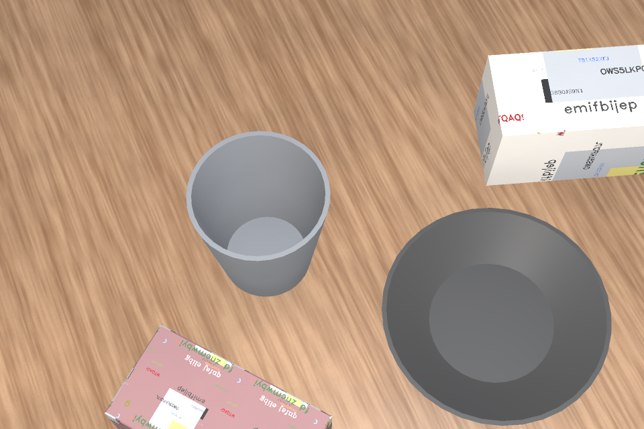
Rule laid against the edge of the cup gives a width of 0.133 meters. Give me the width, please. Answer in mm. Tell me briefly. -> The stated value is 133mm.
